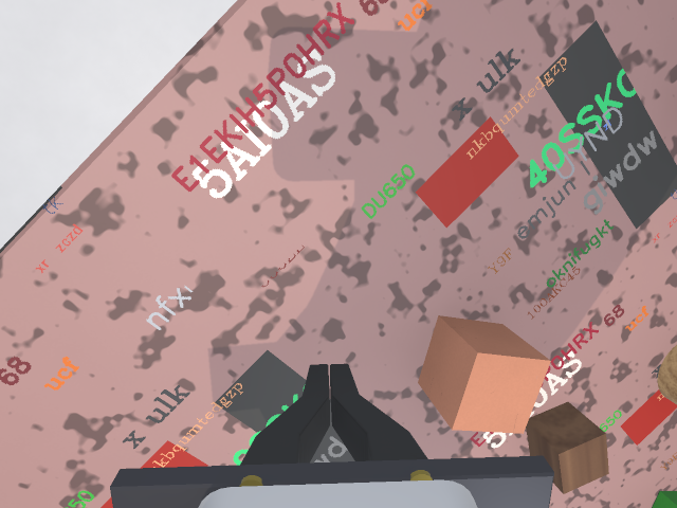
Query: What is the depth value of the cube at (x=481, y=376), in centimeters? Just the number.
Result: 15.3
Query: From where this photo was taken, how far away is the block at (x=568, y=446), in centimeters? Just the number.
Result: 18.5
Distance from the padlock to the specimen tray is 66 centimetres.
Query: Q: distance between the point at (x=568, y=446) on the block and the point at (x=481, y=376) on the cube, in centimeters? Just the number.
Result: 6.6
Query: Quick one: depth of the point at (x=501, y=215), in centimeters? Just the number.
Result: 17
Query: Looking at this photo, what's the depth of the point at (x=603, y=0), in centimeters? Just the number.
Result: 15.6
